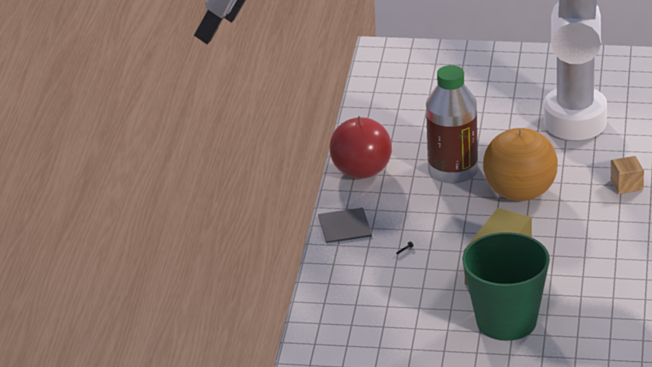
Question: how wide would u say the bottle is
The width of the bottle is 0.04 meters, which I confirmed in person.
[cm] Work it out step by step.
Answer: True span = 4.0 cm (from the question)
No estimate is needed, so the answer is 4.0 cm.
